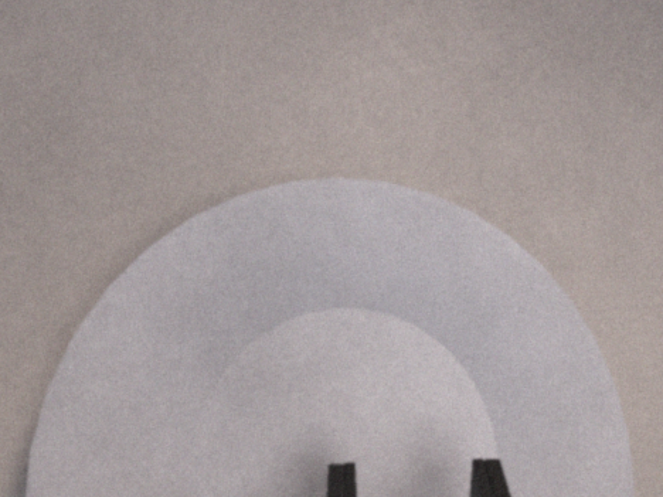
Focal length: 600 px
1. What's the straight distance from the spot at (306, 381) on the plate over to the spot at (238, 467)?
0.026 m
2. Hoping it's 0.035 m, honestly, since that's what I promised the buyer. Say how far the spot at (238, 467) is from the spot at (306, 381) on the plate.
0.026 m
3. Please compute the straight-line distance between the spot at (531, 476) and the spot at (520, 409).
0.017 m
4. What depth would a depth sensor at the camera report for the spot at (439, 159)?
0.18 m
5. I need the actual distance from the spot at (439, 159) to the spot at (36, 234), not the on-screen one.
0.112 m
